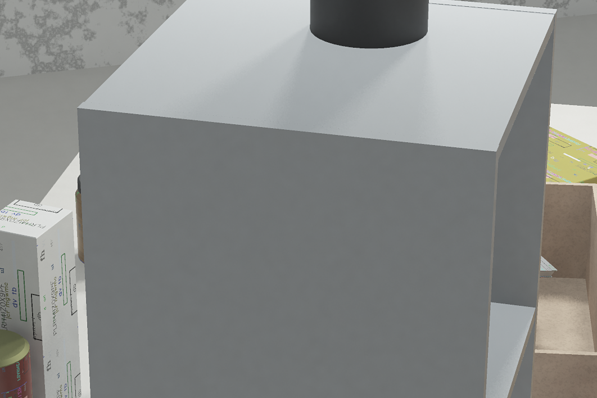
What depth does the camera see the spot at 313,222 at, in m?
1.24 m
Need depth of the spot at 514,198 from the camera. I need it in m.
1.51 m
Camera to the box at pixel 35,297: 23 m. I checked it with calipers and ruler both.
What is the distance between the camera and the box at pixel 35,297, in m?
Roughly 1.81 m. The 23 m figure must have the wrong number or unit.
